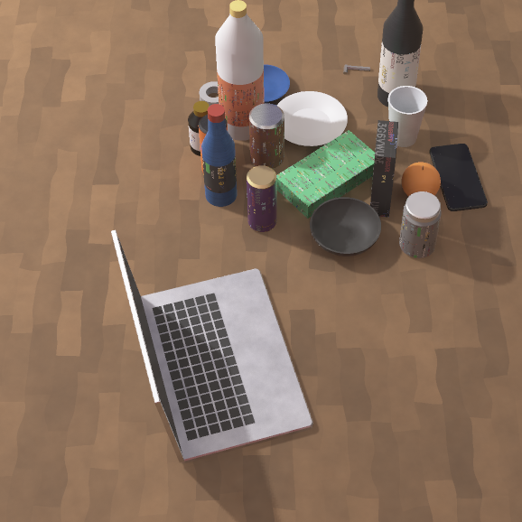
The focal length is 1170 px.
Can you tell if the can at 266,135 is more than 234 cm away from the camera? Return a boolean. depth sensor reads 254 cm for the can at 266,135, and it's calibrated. True
